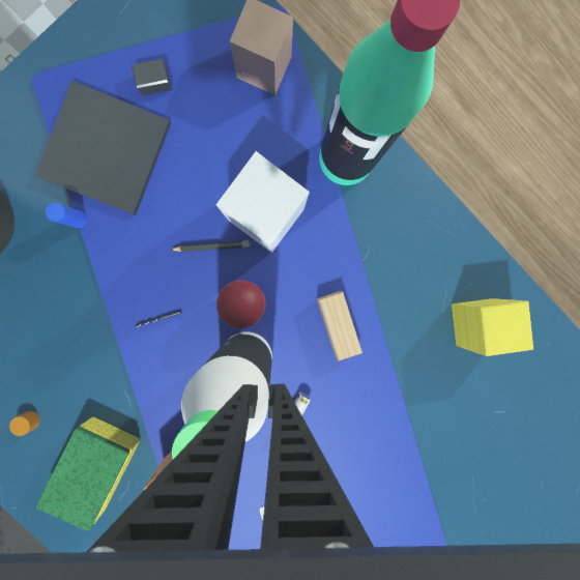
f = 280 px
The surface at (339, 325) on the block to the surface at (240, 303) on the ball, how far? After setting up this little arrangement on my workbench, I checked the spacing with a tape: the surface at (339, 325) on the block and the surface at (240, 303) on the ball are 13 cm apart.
The stated value is 13 cm.
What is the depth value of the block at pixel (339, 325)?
35.5 cm.
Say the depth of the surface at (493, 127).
132.9 cm from the camera.
